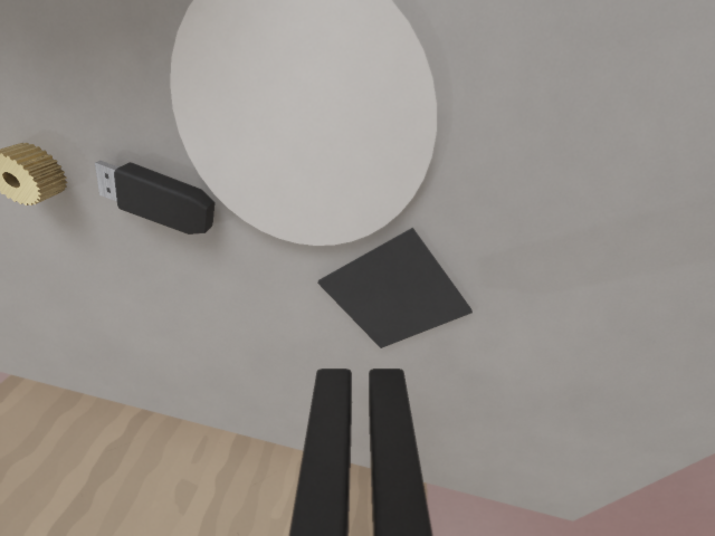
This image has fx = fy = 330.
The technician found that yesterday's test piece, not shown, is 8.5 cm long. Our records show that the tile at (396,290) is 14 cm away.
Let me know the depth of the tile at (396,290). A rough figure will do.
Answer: 14 cm
